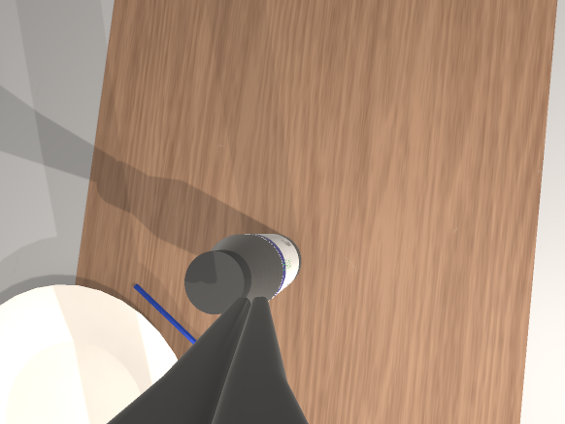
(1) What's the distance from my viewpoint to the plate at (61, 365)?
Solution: It's roughly 33.9 cm from the lens.
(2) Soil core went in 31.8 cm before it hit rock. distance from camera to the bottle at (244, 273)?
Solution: About 17.5 cm from the camera.
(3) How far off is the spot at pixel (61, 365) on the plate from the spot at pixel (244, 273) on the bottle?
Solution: approx 27.2 cm
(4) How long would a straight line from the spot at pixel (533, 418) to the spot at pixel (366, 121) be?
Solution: It comes to 25.8 cm.
